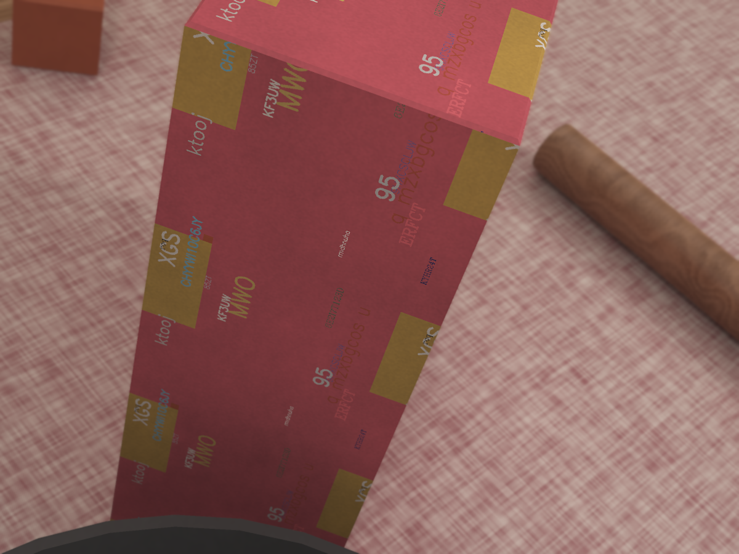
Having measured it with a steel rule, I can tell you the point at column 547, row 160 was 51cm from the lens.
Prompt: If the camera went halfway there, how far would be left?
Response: That comes to 25.5cm.

